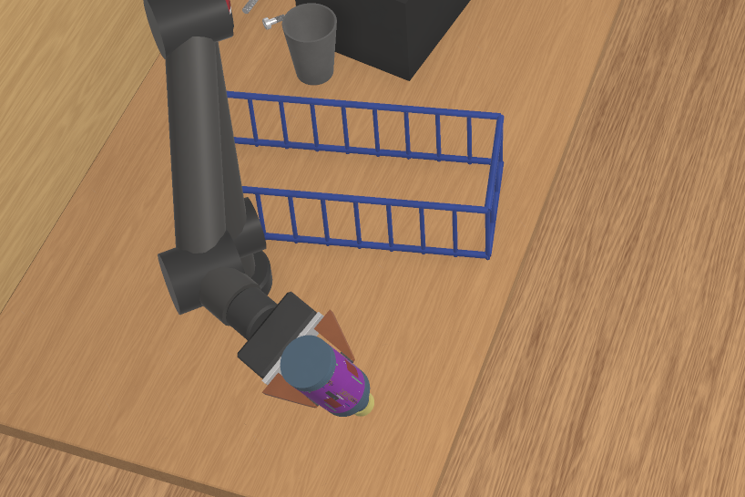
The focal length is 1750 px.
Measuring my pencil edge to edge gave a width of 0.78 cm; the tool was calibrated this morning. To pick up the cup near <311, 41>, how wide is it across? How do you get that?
Distance ≈ 263.1 cm
Edge pixels: (287, 44), (334, 44)
Apparent span = 334 − 287 = 47 px
Physical span = distance × apparent span ÷ focal length = 263.1 × 47 ÷ 1750 = 7.1 cm
